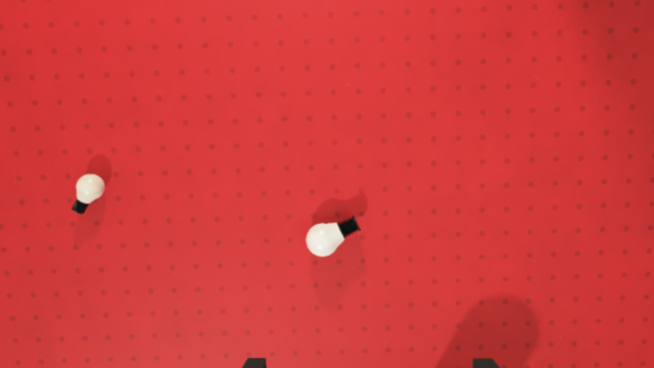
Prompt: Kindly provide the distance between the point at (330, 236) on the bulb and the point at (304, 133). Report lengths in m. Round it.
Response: Close to 0.1 meters.

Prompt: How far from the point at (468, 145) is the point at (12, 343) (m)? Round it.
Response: About 0.49 meters.

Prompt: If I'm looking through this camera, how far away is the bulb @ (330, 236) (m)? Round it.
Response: Looks like 0.44 meters.

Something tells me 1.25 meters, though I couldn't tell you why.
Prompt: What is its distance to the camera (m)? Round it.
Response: 0.44 meters.

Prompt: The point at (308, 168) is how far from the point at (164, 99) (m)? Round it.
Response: ~0.15 meters

